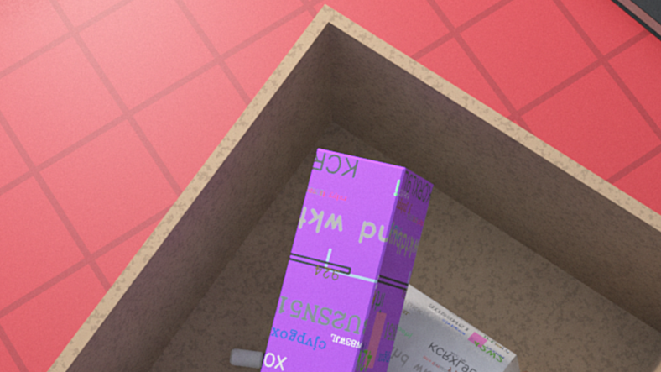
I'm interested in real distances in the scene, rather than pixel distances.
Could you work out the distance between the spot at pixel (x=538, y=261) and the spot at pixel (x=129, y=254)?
around 193 millimeters
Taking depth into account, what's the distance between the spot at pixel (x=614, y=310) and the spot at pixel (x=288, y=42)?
around 205 millimeters
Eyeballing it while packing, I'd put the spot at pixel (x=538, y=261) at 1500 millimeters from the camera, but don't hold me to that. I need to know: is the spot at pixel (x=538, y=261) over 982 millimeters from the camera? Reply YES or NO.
NO
